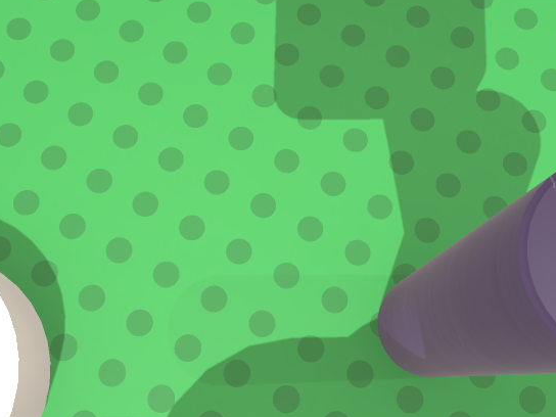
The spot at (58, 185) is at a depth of 146 mm.
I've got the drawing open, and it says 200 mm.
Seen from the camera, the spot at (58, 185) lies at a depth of 200 mm.
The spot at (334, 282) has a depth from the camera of 196 mm.
